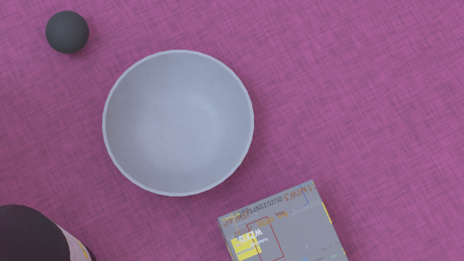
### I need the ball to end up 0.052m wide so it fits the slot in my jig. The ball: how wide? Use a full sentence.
Measured across, the ball comes to 0.042m.

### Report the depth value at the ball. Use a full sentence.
The ball has a depth from the camera of 0.834m.

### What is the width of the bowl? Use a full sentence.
The true width of the bowl is 0.142m.

